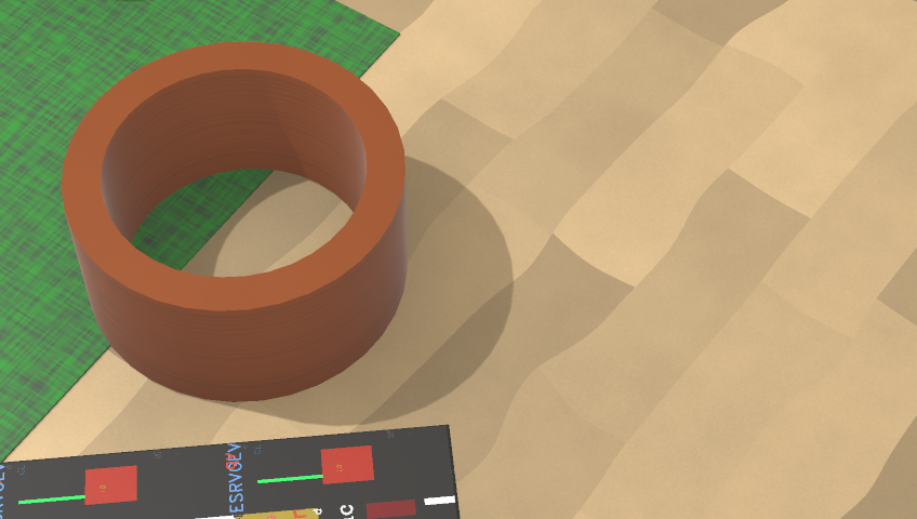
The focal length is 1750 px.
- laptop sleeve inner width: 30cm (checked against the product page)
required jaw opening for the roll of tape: 9.4cm.
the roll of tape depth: 54.6cm.
